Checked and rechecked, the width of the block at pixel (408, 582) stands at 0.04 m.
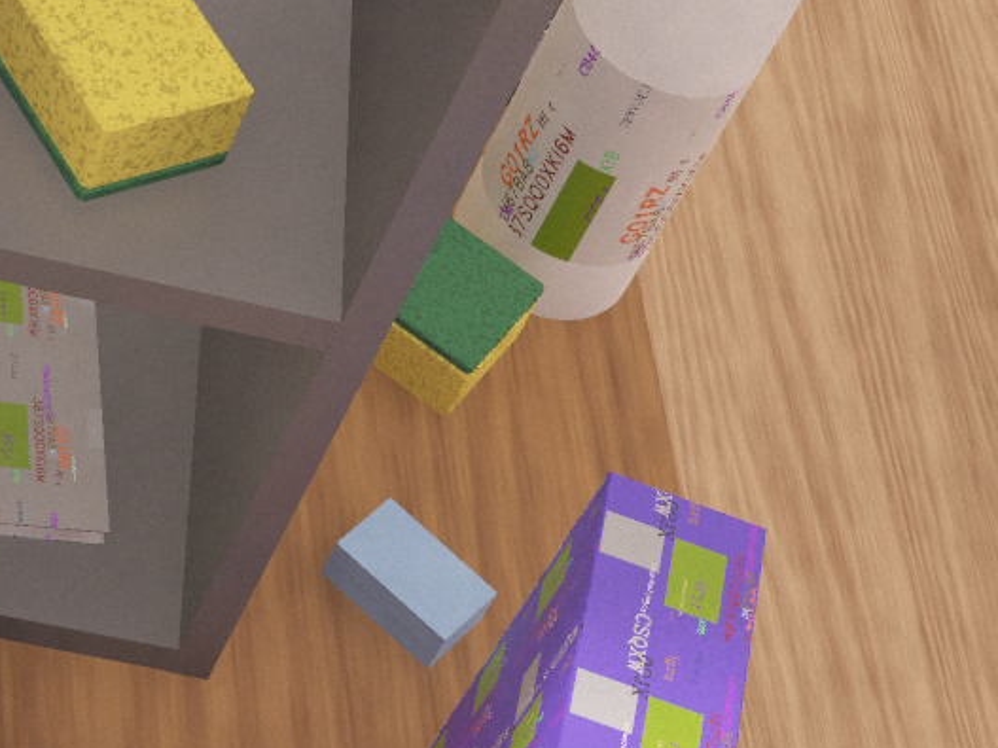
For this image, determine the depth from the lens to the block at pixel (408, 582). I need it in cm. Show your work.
Real size ≈ 4.0 cm, as given
Opposite edges: (373, 620), (442, 544)
Size in the image = √((442 - 373)² + (620 - 544)²) = 103 px
Focal length ≈ 3020 px
Distance from the camera = focal length · real size / size in the image = 3020 · 4.0 / 103 = 117.3 cm
